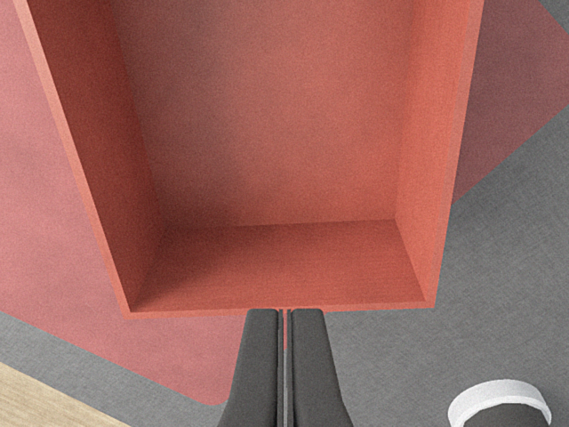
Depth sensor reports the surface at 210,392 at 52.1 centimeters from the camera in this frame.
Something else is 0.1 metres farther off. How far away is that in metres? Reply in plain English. Going by the figure you gave, it's 0.621 metres.
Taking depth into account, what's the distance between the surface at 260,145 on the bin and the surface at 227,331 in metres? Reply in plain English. The distance from the surface at 260,145 on the bin to the surface at 227,331 is 0.216 metres.
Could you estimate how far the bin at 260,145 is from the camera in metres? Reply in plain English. Relative to the camera, the bin at 260,145 sits at a depth of 0.35 metres.
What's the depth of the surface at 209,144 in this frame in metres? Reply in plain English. The depth of the surface at 209,144 is 0.35 metres.
